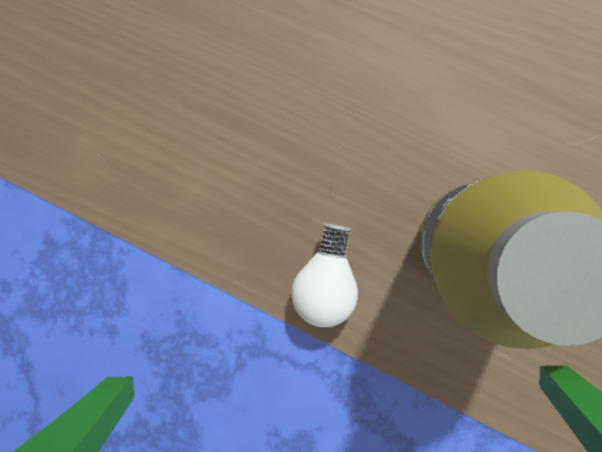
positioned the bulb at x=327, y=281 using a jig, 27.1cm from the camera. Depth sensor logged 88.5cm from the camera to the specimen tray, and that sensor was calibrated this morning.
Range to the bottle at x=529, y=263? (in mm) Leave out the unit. 136
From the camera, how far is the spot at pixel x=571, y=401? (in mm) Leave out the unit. 138
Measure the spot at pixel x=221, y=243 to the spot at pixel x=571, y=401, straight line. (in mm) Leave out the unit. 215
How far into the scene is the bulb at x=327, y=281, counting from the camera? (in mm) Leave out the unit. 271
